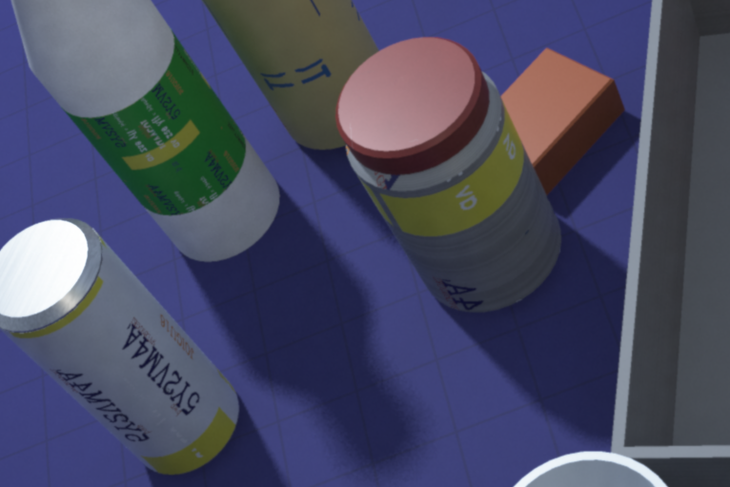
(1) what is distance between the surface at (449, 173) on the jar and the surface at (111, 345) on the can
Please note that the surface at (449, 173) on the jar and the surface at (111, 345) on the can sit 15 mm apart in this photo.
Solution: I think there's been a mix-up: it looks like 15 cm, not 15 mm.
